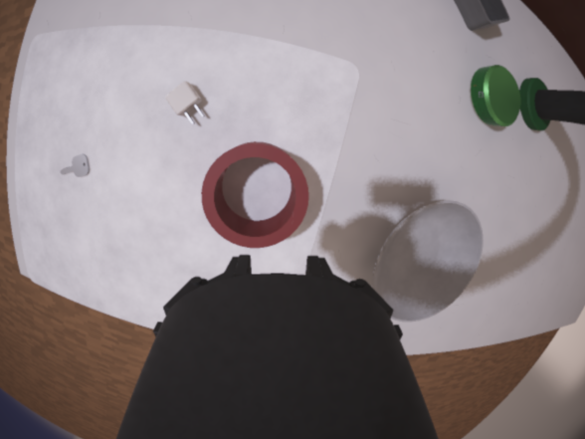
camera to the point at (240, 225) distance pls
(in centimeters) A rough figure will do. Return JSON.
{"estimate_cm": 27}
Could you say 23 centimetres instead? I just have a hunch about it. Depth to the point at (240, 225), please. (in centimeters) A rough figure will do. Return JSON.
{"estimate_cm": 27}
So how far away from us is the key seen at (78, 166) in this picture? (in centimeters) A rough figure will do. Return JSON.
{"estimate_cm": 24}
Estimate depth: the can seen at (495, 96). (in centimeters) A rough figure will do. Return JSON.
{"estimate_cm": 23}
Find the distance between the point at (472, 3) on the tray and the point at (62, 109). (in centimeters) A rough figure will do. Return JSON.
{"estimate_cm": 55}
